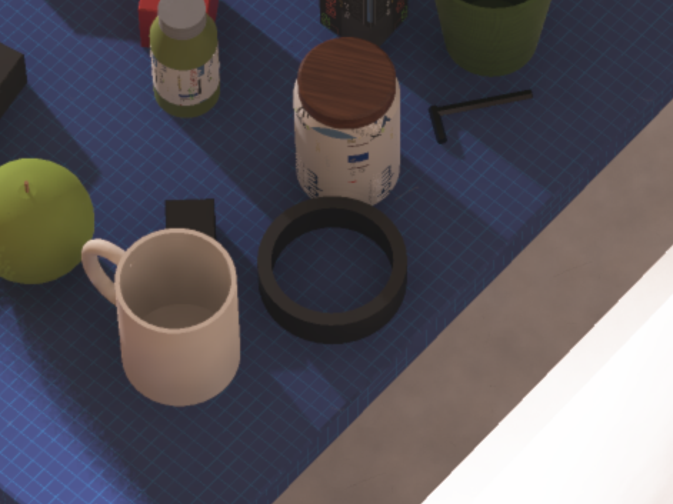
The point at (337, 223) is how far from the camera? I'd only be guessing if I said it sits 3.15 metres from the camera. The camera is 2.9 metres from the point at (337, 223).
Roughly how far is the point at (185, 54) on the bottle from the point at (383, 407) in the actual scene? Around 0.96 metres.
